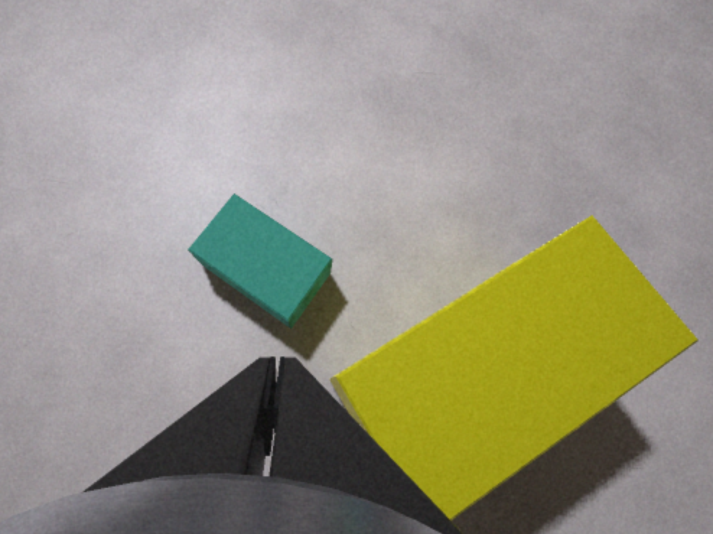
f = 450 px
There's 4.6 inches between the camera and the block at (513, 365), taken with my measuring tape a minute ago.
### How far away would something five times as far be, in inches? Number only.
23

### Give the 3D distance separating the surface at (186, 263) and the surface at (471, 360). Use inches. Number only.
4.4

